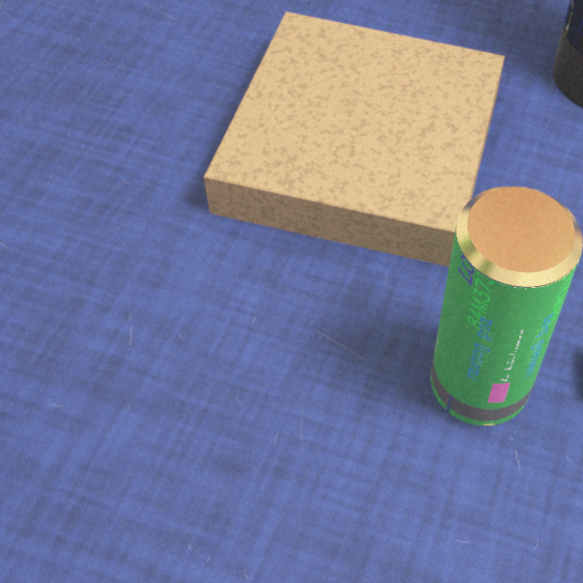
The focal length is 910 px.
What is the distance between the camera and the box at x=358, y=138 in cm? 53.7 cm.
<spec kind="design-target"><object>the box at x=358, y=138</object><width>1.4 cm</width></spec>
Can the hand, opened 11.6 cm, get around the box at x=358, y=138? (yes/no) No.
